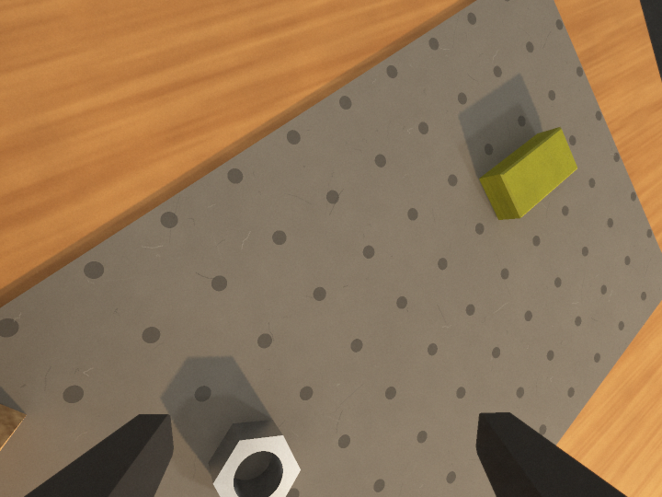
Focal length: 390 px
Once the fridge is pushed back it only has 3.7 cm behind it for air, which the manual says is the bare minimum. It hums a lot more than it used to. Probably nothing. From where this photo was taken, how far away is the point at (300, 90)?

19.1 cm

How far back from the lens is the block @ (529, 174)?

22.5 cm

